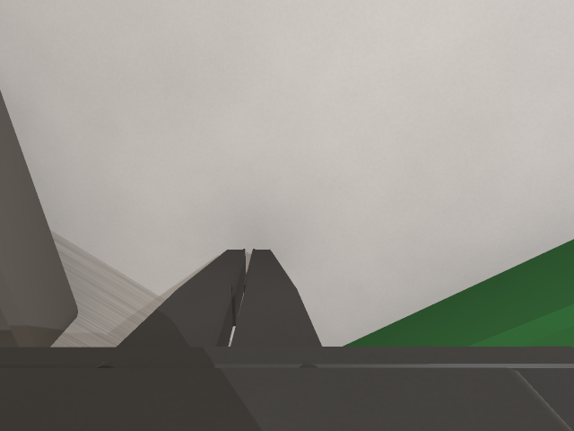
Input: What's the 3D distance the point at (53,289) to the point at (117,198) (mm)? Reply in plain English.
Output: About 50 millimetres.
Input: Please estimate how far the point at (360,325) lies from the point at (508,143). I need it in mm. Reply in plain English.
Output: Looks like 84 millimetres.
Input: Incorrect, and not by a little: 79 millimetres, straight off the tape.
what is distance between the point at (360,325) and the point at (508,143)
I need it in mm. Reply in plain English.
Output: The stated value is 79 millimetres.
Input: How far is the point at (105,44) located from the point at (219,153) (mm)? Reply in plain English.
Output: Straight line: 43 millimetres.
